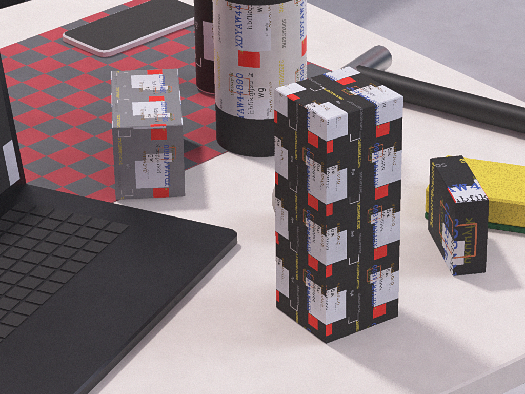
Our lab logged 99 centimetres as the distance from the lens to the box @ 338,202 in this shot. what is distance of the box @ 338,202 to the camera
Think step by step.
Depth ≈ 99.0 cm (as stated)
So the depth is 99.0 cm.
